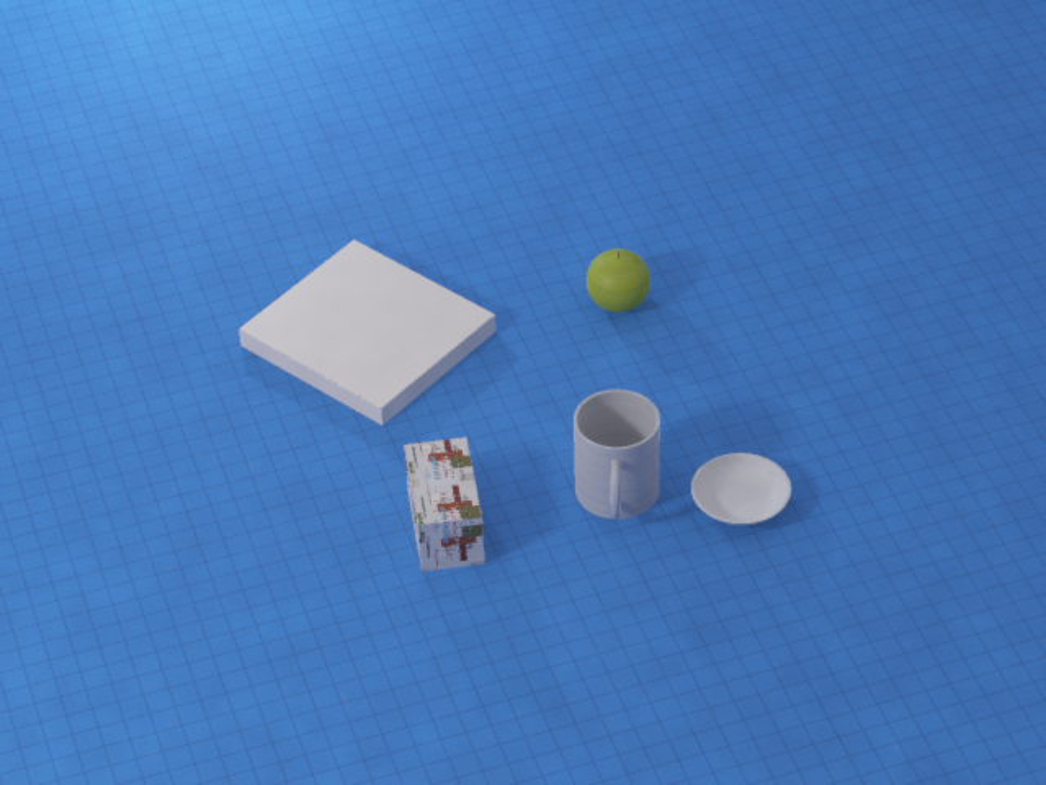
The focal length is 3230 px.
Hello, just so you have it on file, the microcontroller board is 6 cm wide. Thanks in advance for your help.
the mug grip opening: 9 cm
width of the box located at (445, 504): 7 cm
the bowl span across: 10 cm
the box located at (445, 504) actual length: 14 cm
